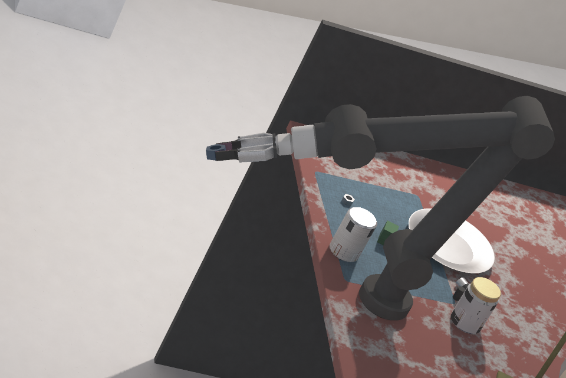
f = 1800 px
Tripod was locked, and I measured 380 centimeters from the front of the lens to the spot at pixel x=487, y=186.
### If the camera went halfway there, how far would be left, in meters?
1.9 m

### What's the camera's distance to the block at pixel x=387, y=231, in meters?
4.18 m

